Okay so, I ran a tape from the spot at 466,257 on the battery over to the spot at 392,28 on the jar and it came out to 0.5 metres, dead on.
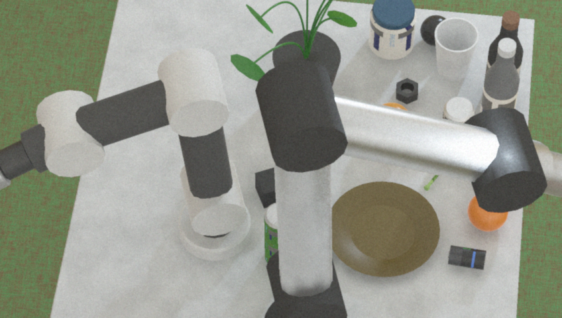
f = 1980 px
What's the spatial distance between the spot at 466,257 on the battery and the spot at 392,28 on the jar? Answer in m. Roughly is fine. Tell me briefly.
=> Based on your figure, 0.5 metres.
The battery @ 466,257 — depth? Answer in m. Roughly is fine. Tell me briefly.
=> That's 3.6 metres.
